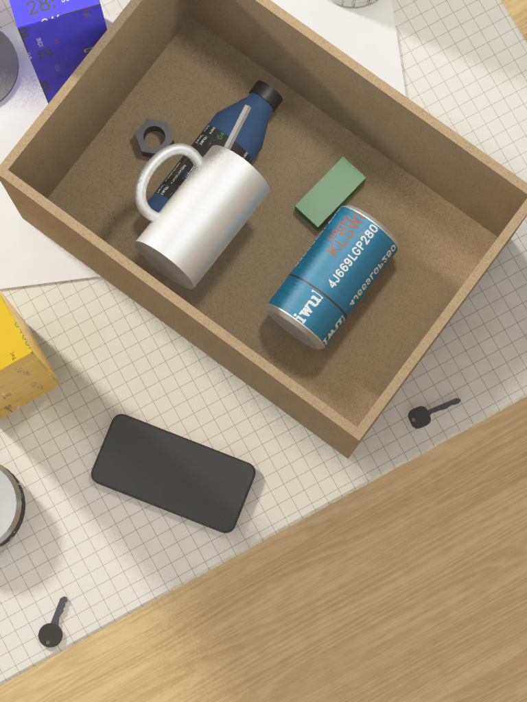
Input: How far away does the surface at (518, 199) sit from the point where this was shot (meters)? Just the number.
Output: 1.44
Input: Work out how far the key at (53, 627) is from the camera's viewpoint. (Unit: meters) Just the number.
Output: 1.52
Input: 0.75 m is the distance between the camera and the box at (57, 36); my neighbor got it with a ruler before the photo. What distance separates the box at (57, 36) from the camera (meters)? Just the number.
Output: 0.75
